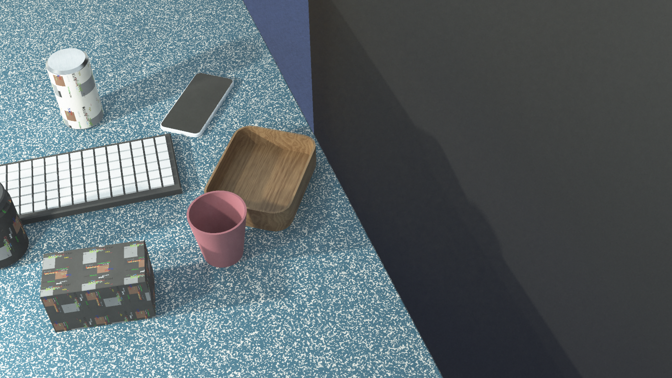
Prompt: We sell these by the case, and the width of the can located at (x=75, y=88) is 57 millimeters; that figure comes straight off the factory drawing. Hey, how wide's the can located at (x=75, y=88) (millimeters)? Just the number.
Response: 57

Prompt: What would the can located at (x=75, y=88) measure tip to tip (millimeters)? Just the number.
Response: 116

